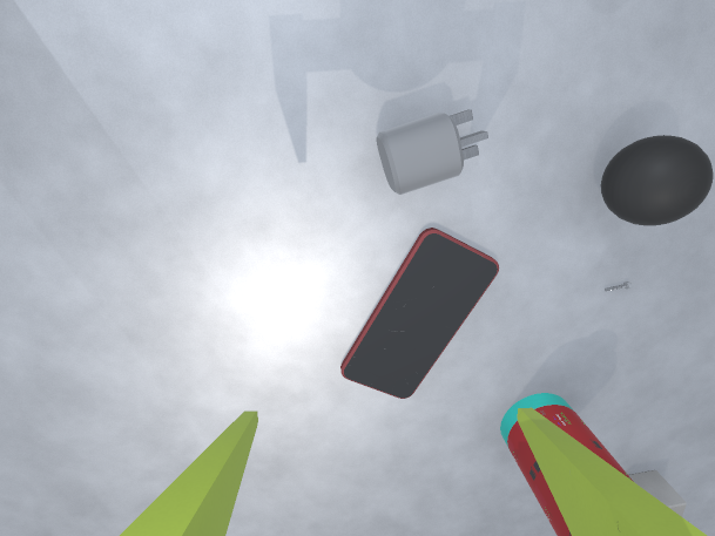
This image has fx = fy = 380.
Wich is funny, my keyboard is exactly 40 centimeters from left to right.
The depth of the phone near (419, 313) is 29 centimeters.
